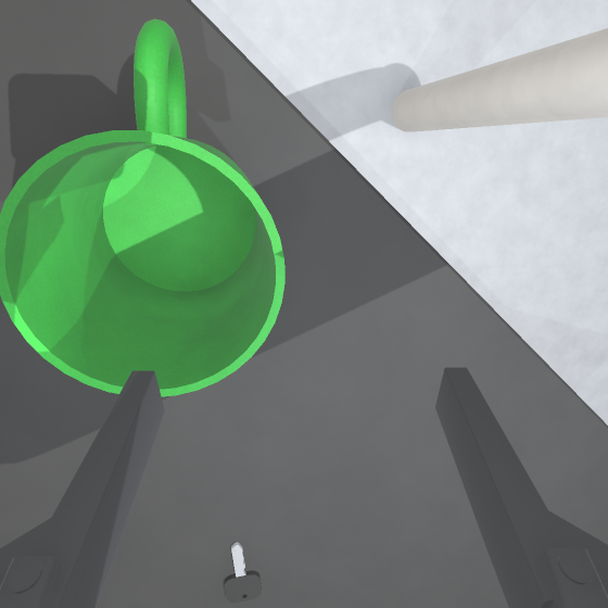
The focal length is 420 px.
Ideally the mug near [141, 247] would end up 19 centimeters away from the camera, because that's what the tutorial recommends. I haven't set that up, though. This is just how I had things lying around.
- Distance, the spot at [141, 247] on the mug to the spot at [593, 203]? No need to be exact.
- My estimate is 128 centimeters.
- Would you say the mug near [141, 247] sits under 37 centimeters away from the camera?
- yes
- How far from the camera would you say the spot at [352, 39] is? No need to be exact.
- Roughly 91 centimeters from the viewpoint.
